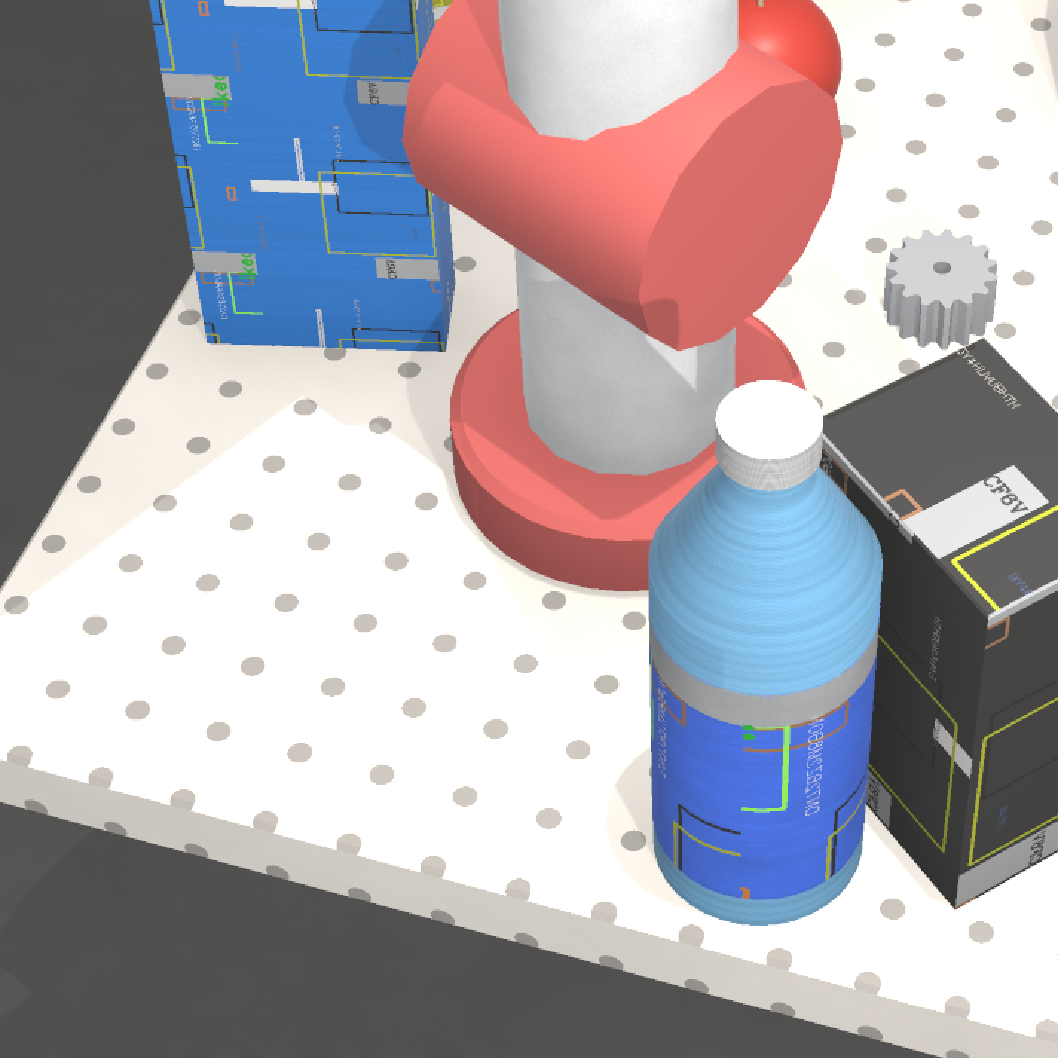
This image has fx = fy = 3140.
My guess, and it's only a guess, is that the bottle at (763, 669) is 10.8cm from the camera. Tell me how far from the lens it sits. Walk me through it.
True size ~ 6.7 cm
Edge pixels: (650, 653), (875, 653)
Size in the image = 875 - 650 = 225 px
Depth = focal length * true size / size in the image = 3140 * 6.7 / 225 = 93.5 cm
